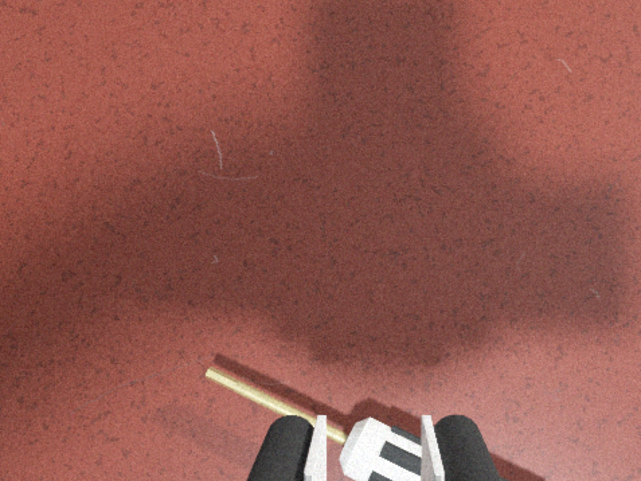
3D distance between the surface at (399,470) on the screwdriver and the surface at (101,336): 106 millimetres
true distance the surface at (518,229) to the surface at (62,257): 150 millimetres
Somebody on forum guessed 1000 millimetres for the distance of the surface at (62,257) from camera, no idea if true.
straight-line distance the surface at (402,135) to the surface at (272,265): 61 millimetres
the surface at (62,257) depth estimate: 222 millimetres
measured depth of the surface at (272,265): 210 millimetres
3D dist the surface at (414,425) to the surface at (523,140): 98 millimetres
